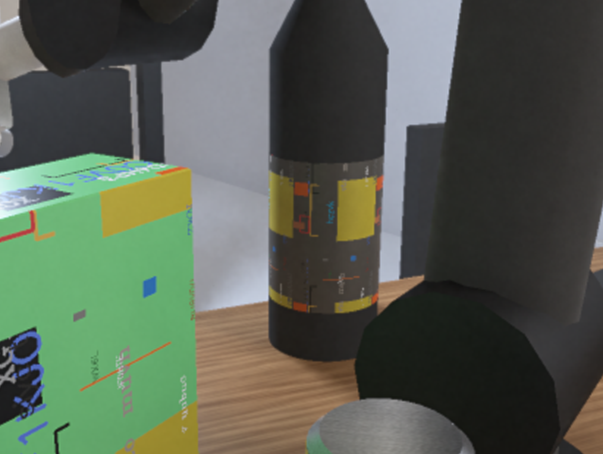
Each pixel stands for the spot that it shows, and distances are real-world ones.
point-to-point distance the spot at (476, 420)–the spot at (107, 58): 13.3 inches.
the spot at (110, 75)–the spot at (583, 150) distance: 74.6 inches.
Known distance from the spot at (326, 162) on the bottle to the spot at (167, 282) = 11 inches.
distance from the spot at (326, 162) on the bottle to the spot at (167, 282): 11 inches.
